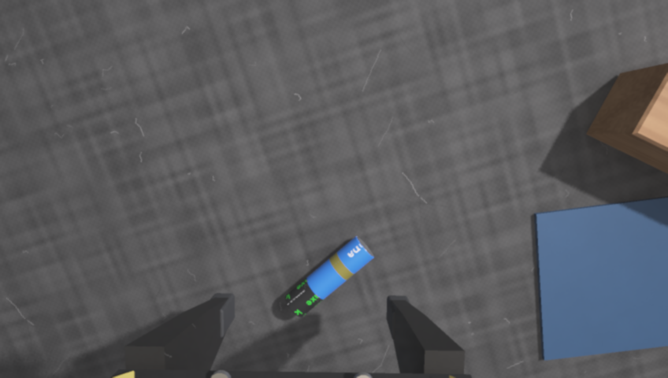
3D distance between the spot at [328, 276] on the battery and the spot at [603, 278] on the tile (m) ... 0.148
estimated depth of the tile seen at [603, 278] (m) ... 0.198
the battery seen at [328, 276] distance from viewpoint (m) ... 0.187
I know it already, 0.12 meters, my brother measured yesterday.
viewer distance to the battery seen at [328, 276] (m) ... 0.12
